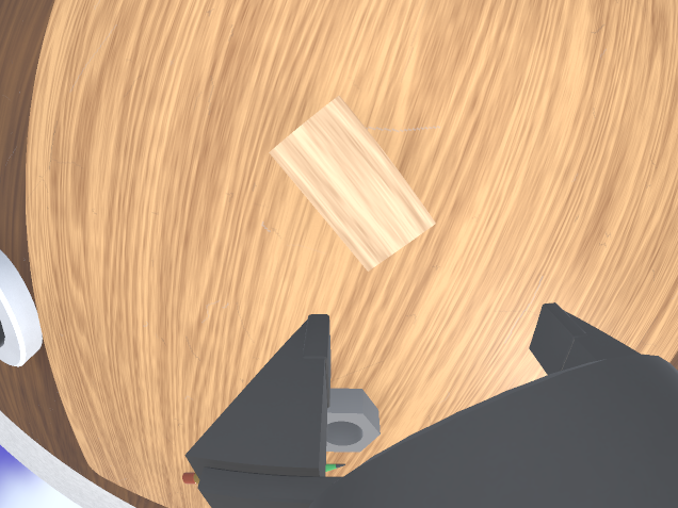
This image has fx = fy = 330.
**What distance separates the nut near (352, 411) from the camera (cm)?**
13.9

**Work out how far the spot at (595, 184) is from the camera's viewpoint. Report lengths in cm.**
11.3

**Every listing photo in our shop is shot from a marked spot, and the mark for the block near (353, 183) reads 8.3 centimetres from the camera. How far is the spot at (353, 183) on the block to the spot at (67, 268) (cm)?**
14.6

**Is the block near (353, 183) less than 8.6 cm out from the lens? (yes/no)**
Yes

